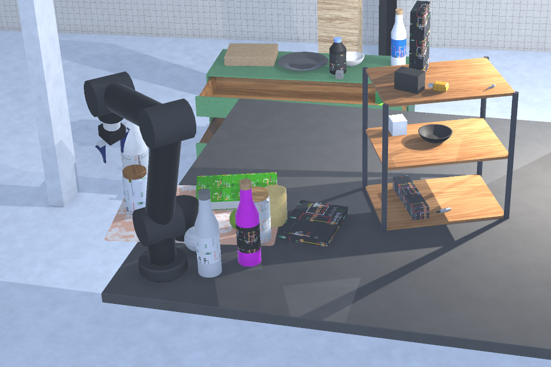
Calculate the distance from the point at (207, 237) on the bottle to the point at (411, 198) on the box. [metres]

0.61 metres

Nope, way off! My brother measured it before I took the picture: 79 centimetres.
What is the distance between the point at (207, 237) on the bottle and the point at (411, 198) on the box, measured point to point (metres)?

0.79 metres

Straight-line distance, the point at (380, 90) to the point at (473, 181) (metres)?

0.62 metres

